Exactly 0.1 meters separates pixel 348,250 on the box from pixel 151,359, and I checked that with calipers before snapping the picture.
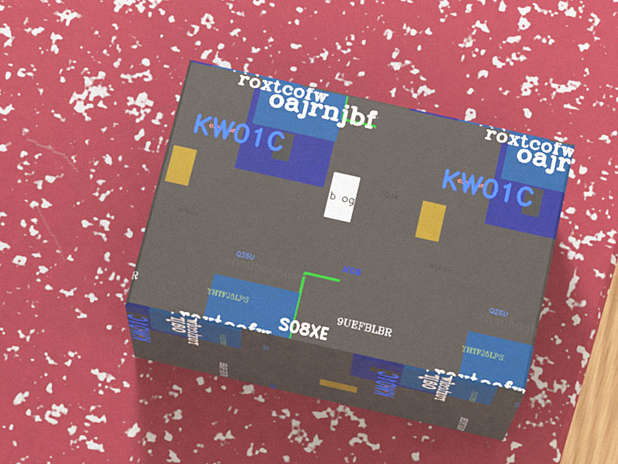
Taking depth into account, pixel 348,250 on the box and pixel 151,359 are 0.1 meters apart.
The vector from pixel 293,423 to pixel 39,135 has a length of 0.15 meters.
